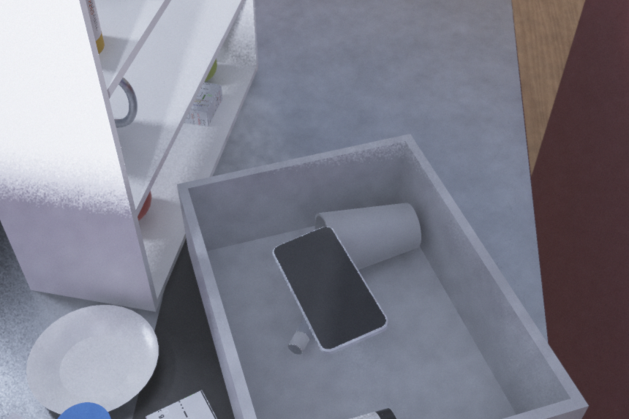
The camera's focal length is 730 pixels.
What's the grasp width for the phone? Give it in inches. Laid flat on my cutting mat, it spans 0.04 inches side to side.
Roughly 3 inches. The 0.04 inches figure must have the wrong number or unit.
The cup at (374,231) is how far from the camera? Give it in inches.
34.4 inches
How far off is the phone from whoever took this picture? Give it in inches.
31.3 inches
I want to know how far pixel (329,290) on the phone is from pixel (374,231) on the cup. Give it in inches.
4.6 inches
